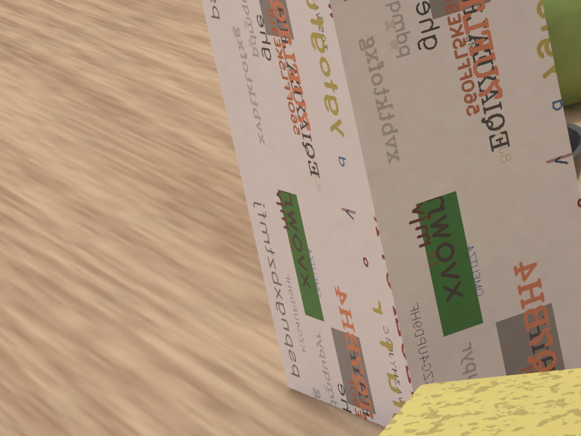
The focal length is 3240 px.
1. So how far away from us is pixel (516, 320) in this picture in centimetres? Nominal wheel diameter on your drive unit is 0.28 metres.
93.1cm
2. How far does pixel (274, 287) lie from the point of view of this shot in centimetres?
99.1cm
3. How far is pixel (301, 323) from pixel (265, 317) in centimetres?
11.2cm
